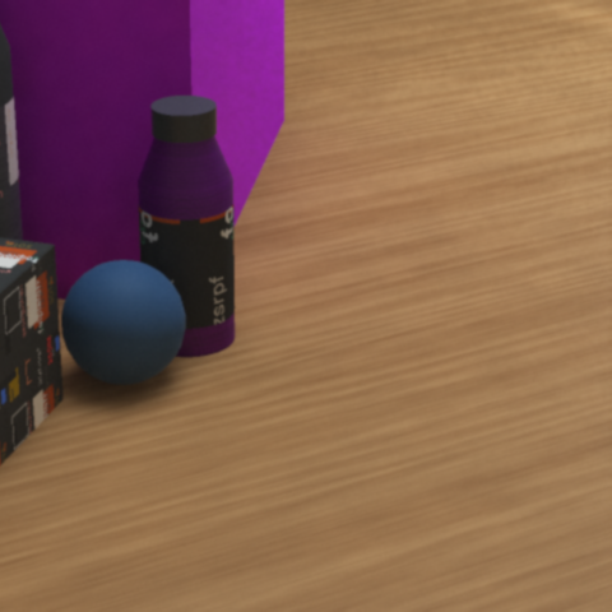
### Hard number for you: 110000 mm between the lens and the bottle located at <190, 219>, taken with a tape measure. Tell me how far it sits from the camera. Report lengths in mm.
That 110000 mm doesn't fit this picture. I'd estimate 830 mm.

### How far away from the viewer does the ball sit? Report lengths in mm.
800 mm

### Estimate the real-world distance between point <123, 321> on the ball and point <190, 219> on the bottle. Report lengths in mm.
63 mm

